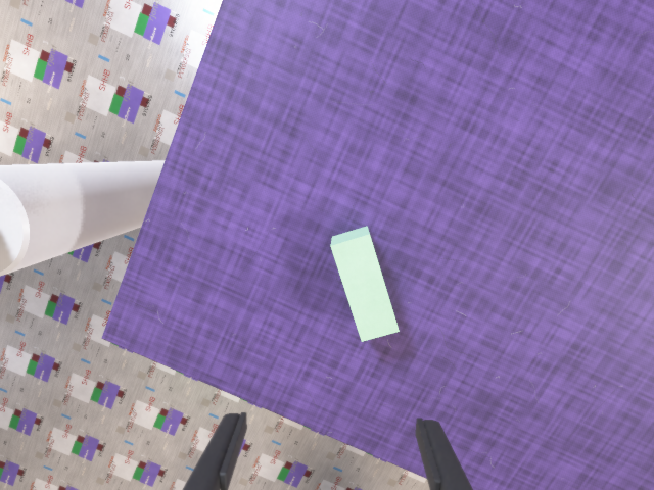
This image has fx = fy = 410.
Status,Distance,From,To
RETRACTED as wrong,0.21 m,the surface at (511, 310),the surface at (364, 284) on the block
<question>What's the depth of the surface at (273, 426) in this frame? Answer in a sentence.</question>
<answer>The surface at (273, 426) has a depth from the camera of 1.152 m.</answer>
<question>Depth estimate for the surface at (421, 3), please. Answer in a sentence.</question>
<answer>Along the camera's viewing axis, the surface at (421, 3) is 0.293 m out.</answer>
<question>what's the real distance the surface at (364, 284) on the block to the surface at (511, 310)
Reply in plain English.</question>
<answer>Straight-line distance, the surface at (364, 284) on the block to the surface at (511, 310): 0.132 m.</answer>
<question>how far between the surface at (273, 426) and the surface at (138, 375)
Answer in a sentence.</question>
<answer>The straight-line distance between the surface at (273, 426) and the surface at (138, 375) is 0.4 m.</answer>
